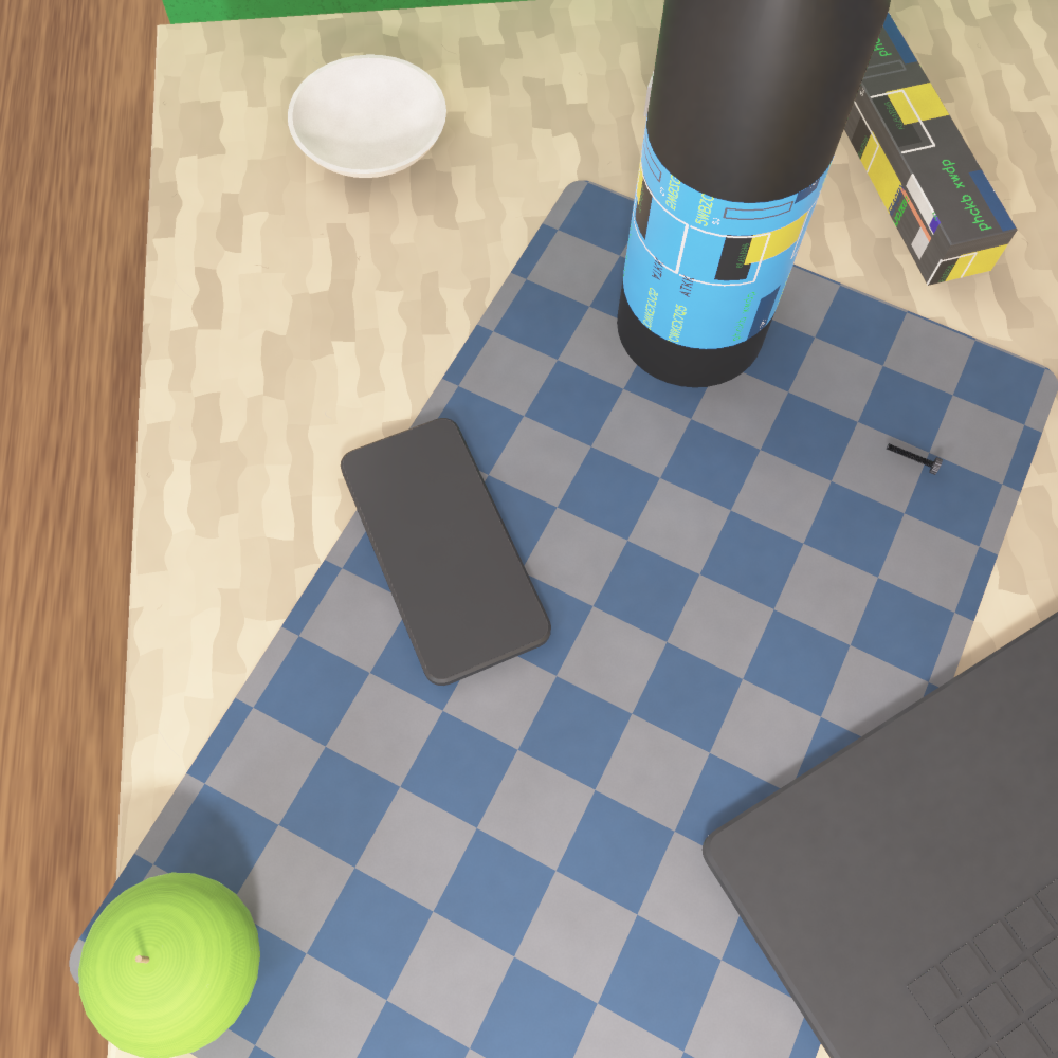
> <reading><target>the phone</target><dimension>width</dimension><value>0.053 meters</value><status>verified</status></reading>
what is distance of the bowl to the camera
0.532 meters
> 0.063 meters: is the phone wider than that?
no
